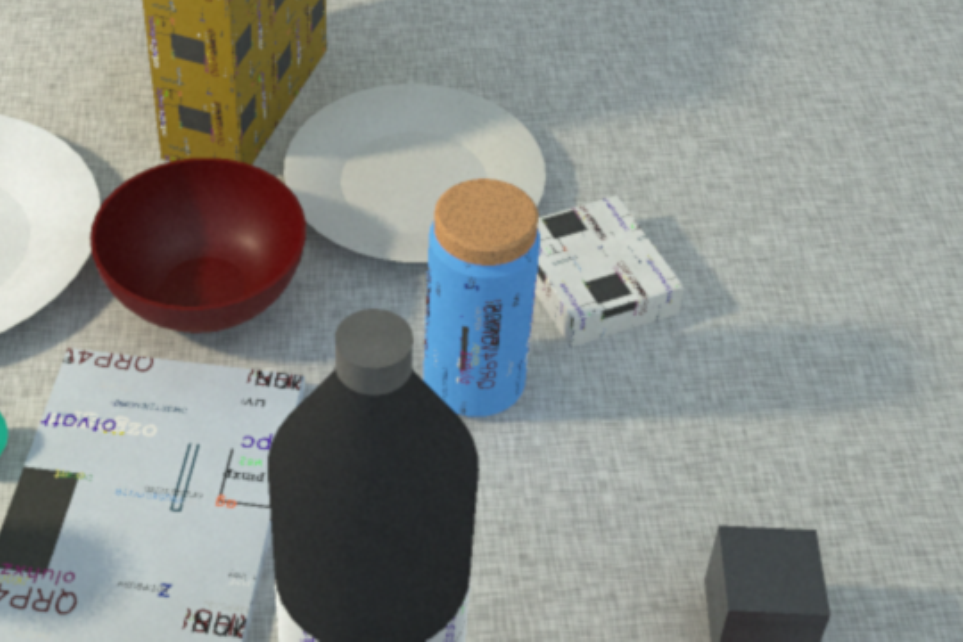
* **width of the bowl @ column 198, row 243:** 134 mm
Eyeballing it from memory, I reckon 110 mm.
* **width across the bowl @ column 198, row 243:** 134 mm
